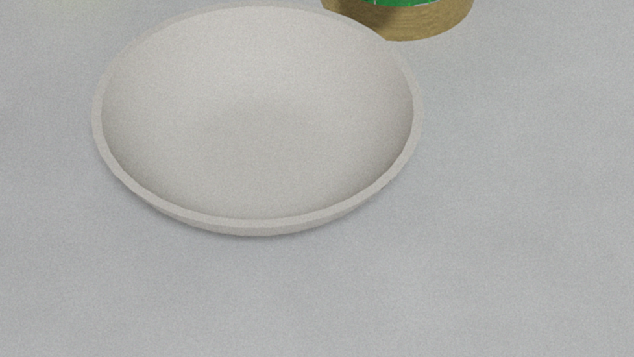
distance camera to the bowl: 56 cm.
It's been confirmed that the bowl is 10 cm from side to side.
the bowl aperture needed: 10 cm.
